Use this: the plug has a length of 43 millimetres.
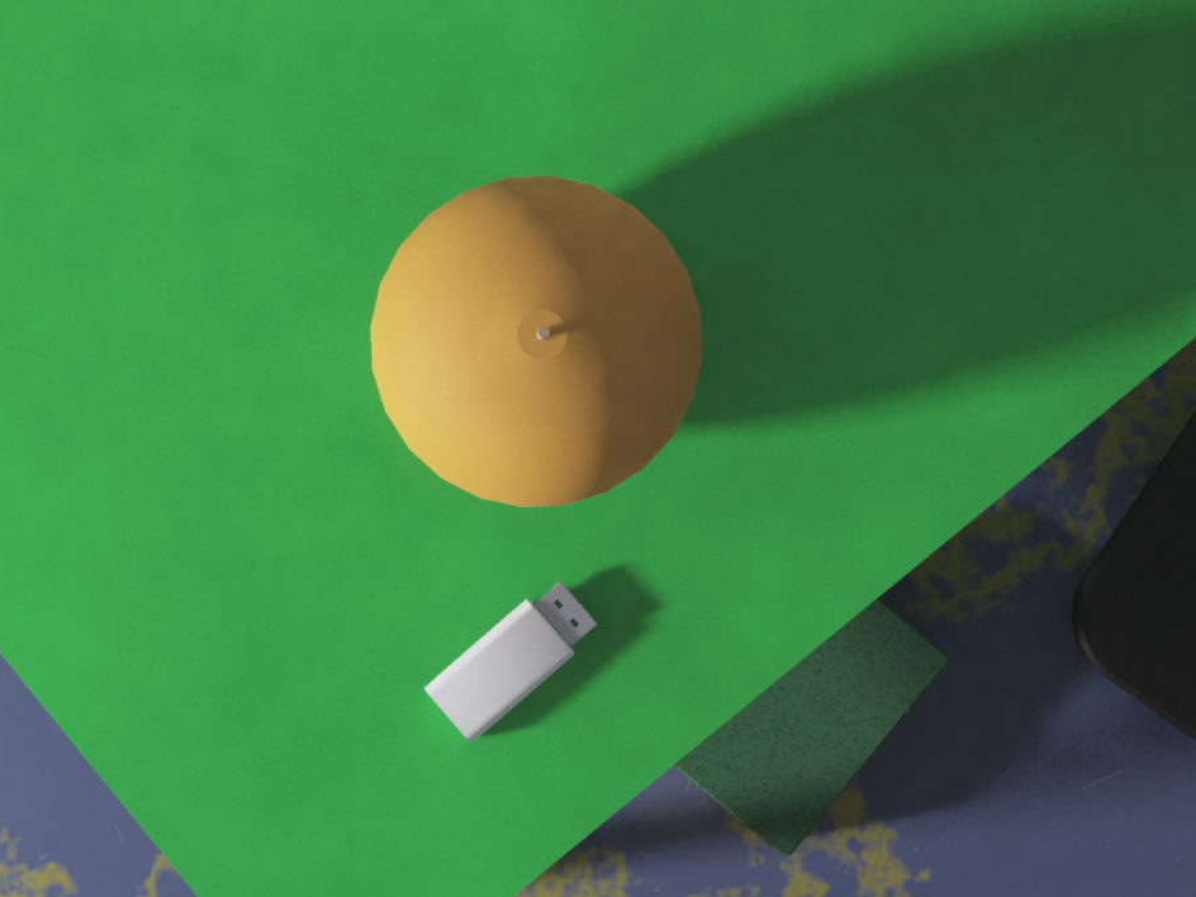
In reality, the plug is 18 millimetres wide.
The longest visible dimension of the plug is 43 millimetres.
